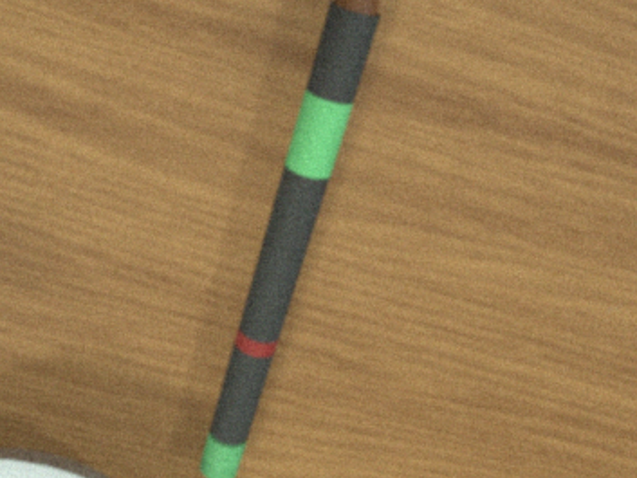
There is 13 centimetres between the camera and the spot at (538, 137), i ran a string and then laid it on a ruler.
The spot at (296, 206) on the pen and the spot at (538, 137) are 4.1 centimetres apart.
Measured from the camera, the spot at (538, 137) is 13 centimetres away.
